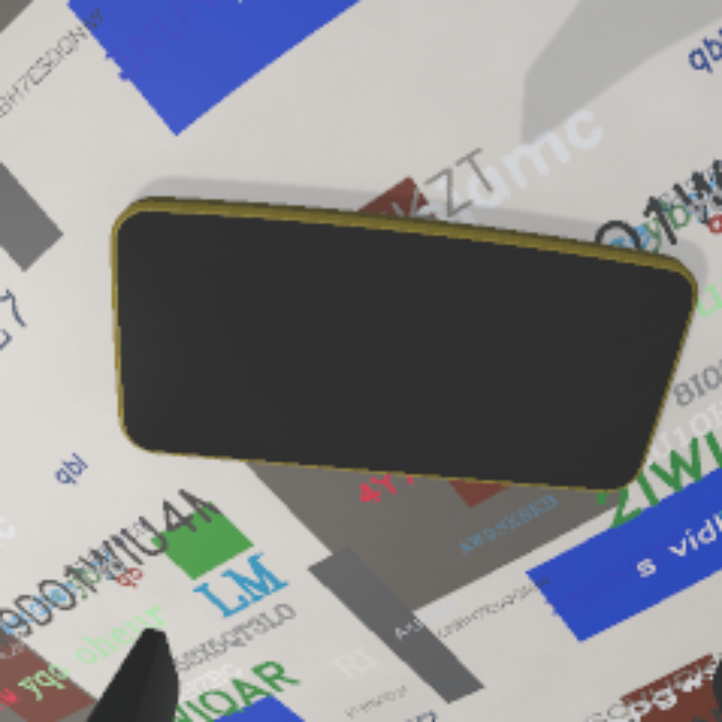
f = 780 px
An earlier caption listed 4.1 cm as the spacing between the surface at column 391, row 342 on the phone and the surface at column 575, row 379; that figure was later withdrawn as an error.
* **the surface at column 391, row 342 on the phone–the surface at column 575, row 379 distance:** 5 cm
